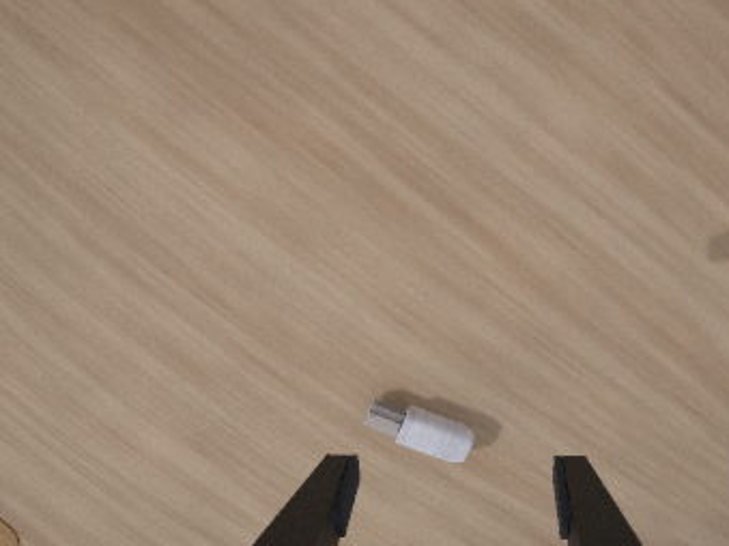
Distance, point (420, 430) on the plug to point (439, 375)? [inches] The segment joining point (420, 430) on the plug and point (439, 375) has a length of 1 in.
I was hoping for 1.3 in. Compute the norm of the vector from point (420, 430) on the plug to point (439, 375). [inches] From point (420, 430) on the plug to point (439, 375) it is 1 in.
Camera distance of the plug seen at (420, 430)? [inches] Along the camera's viewing axis, the plug seen at (420, 430) is 11.4 in out.
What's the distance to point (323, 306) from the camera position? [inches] The depth at point (323, 306) is 11.5 in.
